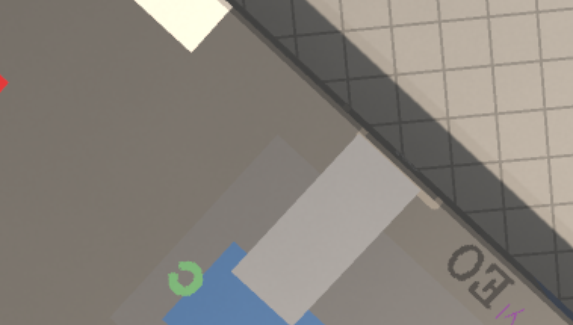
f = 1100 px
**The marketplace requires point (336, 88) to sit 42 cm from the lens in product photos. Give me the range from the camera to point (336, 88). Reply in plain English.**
Roughly 19.6 cm.

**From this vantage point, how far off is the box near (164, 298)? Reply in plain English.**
17.8 cm from the camera.

